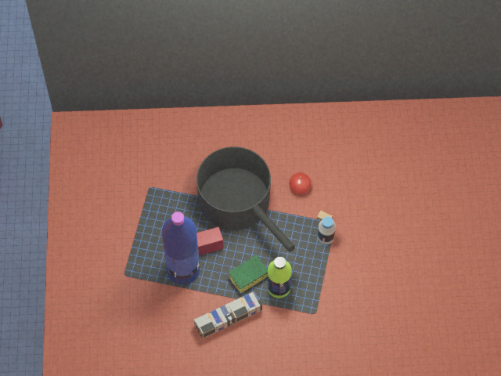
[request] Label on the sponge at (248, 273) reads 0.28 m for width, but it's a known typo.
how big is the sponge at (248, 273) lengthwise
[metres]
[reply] 0.09 m.
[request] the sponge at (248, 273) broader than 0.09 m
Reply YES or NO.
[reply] NO.
